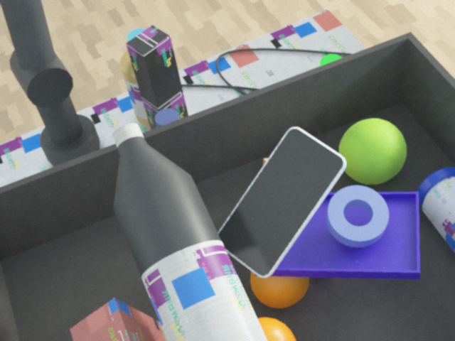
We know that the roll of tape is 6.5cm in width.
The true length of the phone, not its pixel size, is 15.4cm.
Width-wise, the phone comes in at 7.5cm.
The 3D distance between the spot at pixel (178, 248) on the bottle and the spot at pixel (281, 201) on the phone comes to 14cm.
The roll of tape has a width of 6.5cm.
